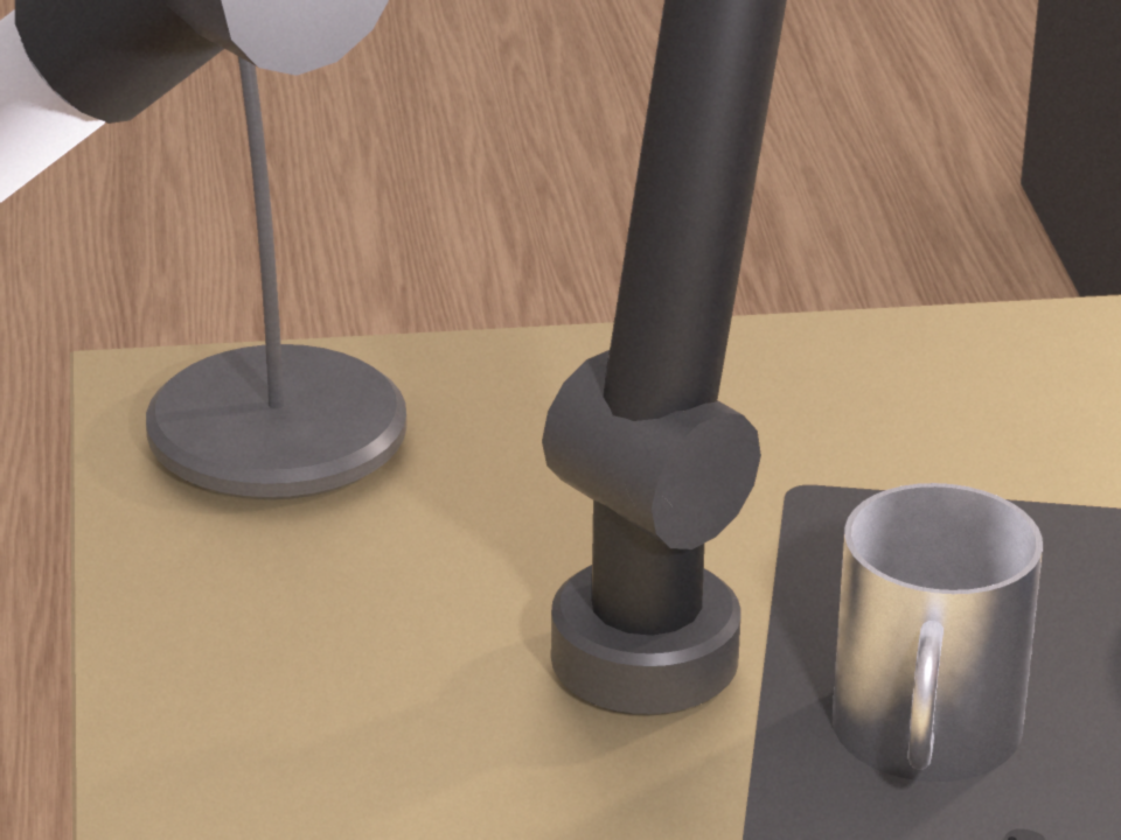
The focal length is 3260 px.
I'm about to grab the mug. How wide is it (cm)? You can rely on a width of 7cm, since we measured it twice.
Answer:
7
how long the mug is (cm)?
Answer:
11
